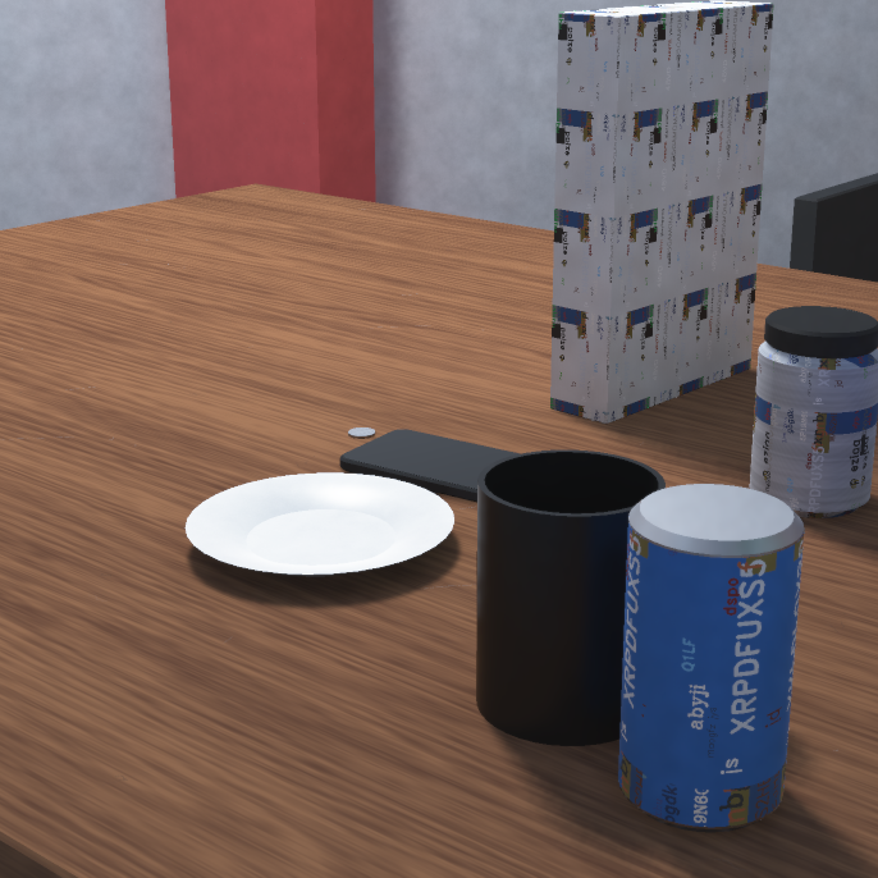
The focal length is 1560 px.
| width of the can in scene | 6.4 cm |
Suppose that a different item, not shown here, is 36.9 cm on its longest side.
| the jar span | 12.4 cm |
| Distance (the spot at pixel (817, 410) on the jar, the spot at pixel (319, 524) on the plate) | 29 cm |
